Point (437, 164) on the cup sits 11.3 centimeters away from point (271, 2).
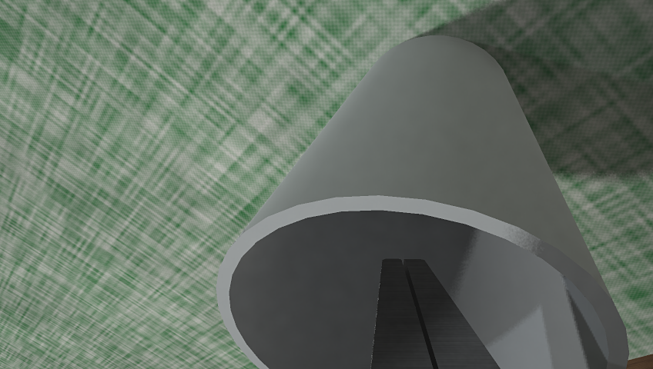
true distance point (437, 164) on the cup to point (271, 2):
11.3 centimeters.
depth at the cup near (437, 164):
7.6 centimeters.
